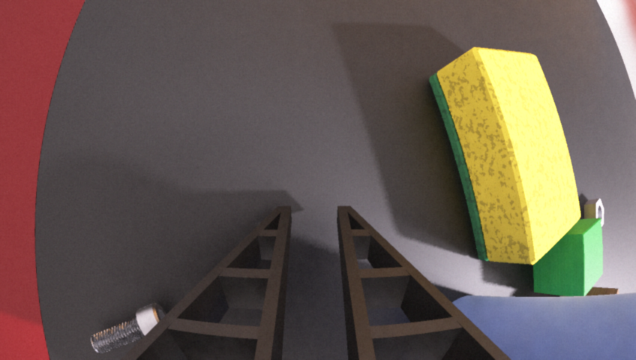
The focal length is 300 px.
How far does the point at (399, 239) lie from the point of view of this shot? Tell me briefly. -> The camera sees the point at (399, 239) at a depth of 0.126 m.
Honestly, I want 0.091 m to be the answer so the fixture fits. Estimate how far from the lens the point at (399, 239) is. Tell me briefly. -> The point at (399, 239) has a depth from the camera of 0.126 m.
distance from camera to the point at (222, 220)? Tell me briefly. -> The camera sees the point at (222, 220) at a depth of 0.105 m.
